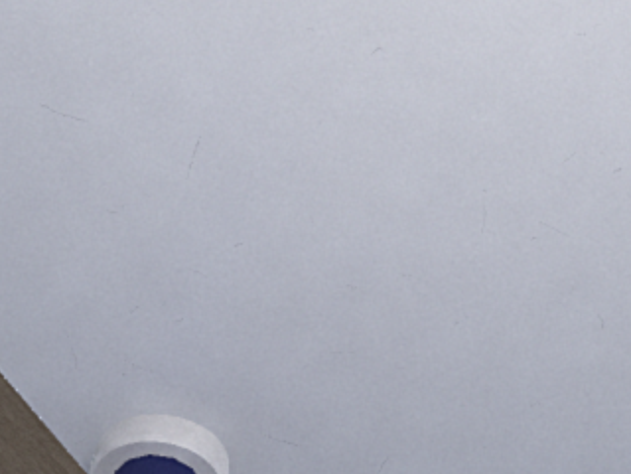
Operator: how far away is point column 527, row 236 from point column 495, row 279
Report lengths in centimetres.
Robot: 3.4
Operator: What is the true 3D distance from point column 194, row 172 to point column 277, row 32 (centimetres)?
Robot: 9.4
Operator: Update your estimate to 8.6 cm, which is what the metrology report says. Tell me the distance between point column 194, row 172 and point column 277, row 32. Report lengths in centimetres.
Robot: 8.6
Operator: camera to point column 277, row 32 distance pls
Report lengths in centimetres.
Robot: 41.3
